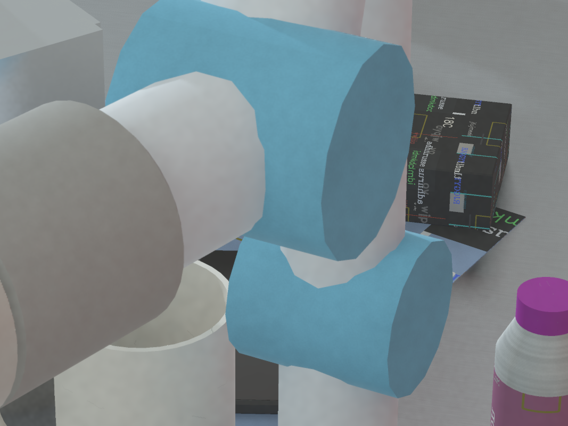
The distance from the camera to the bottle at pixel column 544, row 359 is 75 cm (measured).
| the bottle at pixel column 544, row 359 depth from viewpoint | 75 cm |
